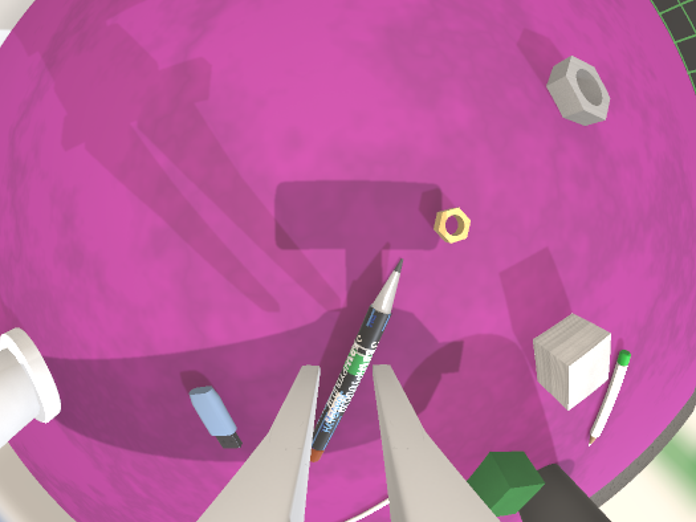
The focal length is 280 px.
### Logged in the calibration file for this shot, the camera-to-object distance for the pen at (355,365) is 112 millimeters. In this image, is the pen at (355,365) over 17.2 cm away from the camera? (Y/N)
N

